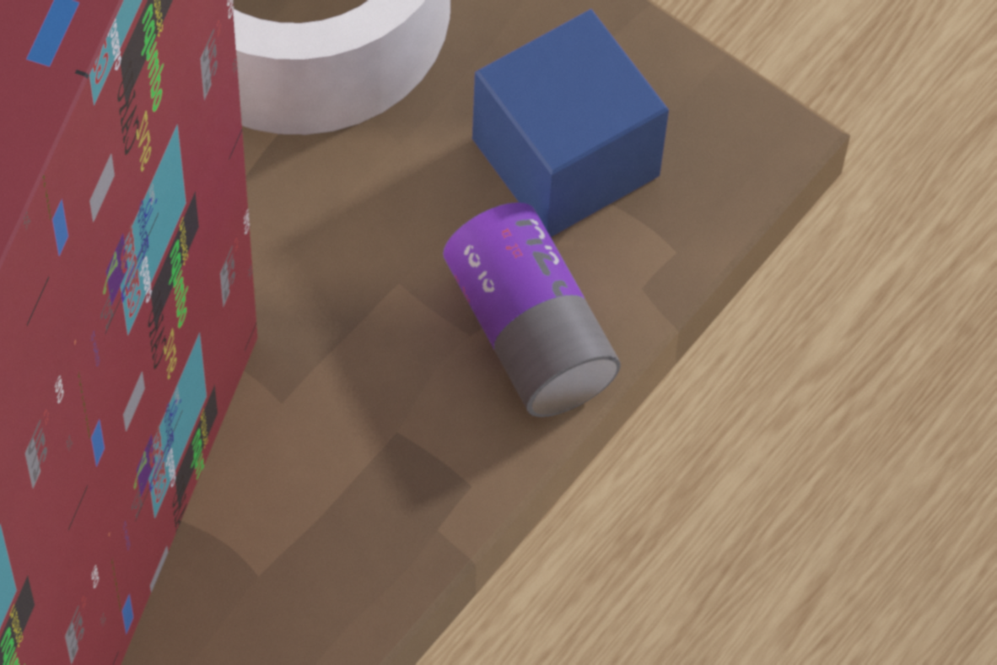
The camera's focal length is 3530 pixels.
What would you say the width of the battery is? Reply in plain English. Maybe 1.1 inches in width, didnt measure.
Probably around 1.3 inches.
